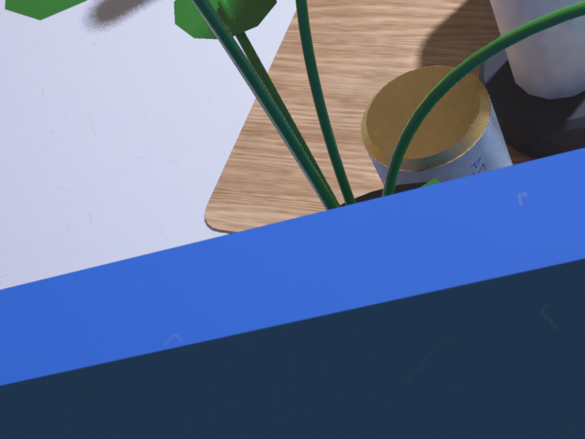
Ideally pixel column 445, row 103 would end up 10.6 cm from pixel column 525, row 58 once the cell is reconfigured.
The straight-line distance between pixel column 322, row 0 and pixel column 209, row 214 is 18.5 cm.
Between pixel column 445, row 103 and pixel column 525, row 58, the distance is 9.4 cm.
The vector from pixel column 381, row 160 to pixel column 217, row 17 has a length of 25.3 cm.
